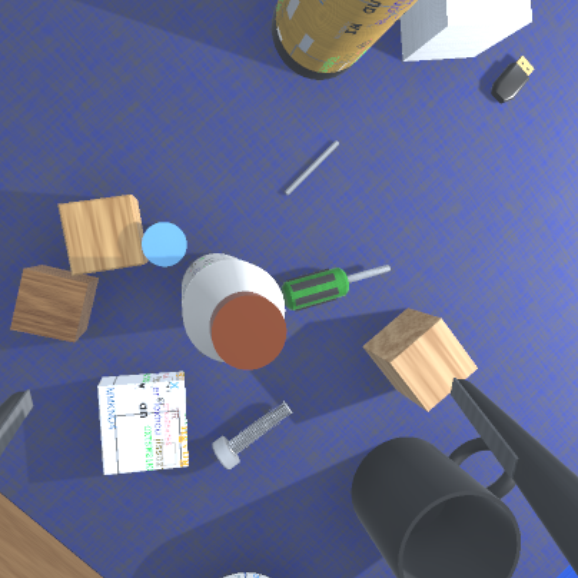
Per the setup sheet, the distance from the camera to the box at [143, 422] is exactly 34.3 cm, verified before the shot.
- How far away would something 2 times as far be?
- 68.6 cm
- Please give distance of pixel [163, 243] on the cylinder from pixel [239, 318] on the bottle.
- 13.2 cm
